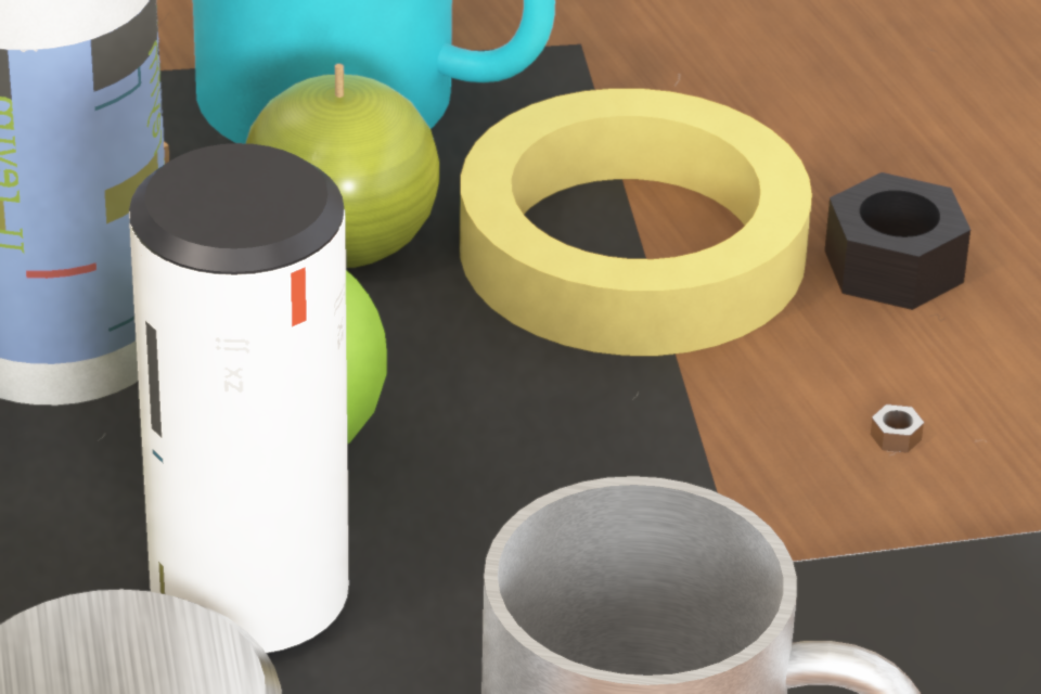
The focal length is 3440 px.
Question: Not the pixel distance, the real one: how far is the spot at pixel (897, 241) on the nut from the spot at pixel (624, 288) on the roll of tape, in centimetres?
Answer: Roughly 8.9 centimetres.

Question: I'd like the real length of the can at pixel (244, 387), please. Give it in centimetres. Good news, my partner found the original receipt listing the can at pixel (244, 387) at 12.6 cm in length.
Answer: 12.6 centimetres.

